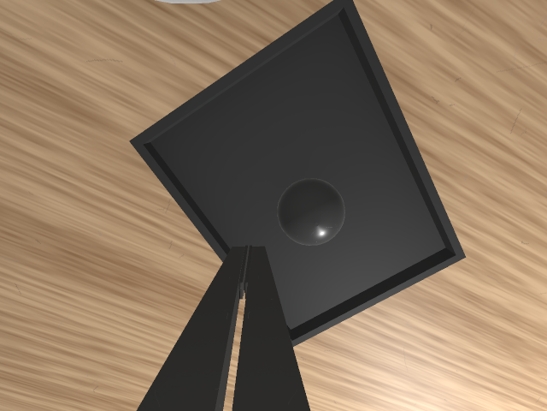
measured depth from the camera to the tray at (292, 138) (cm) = 18.8
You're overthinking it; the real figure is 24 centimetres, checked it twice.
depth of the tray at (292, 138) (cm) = 24
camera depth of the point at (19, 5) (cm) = 20.6
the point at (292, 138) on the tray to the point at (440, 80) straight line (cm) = 13
